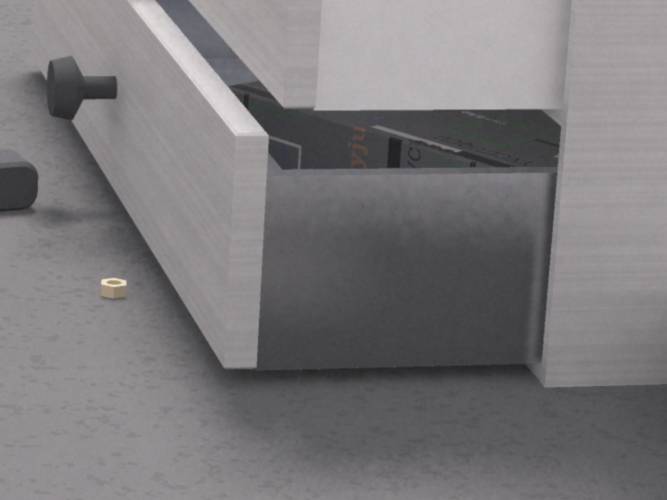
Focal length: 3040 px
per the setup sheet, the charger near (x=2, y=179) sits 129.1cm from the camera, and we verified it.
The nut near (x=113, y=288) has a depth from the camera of 118.9cm.
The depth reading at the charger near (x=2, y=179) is 129.1cm.
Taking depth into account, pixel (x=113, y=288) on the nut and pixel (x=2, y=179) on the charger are 12.4cm apart.
